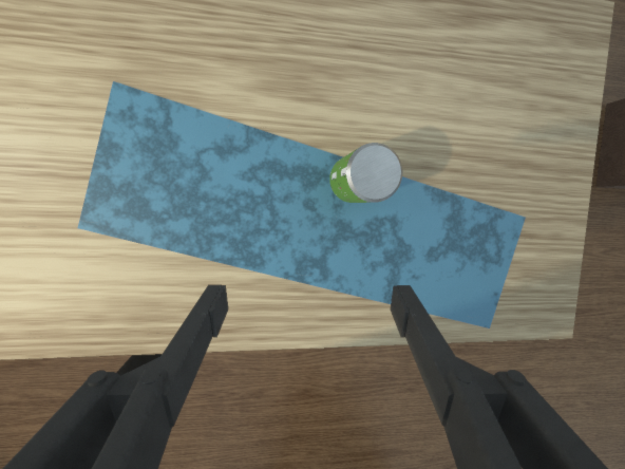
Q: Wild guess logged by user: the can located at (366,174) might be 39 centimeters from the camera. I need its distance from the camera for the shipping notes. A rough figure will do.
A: 37 centimeters
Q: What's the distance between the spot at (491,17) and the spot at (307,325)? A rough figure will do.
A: 59 centimeters
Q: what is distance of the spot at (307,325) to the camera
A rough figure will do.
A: 50 centimeters
